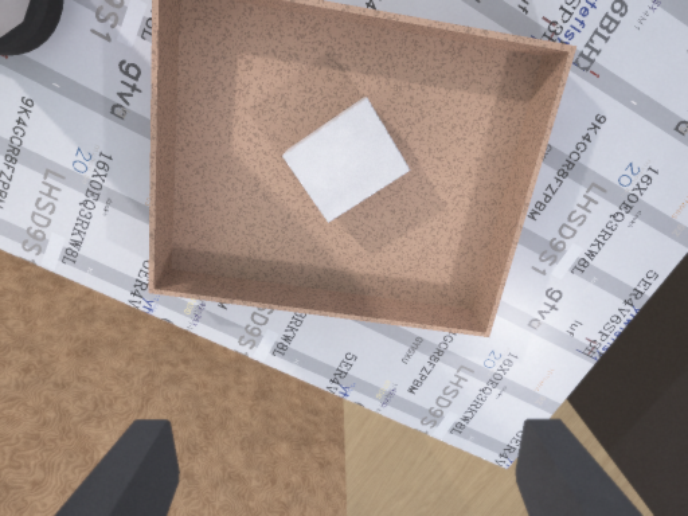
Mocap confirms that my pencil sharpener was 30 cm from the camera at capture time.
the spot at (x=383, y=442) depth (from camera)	159.3 cm
